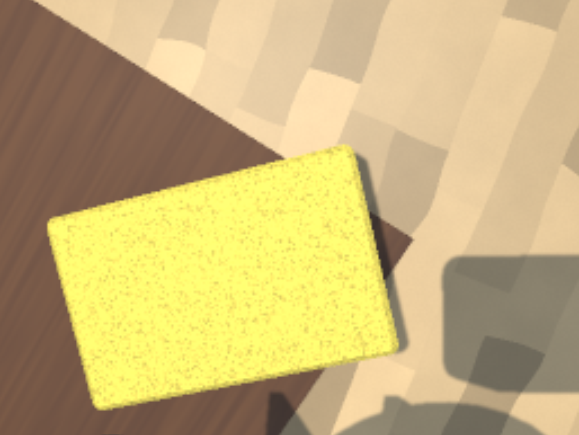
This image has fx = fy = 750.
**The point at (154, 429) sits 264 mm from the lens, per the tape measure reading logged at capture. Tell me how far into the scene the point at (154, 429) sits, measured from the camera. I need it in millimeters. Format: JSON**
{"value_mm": 264}

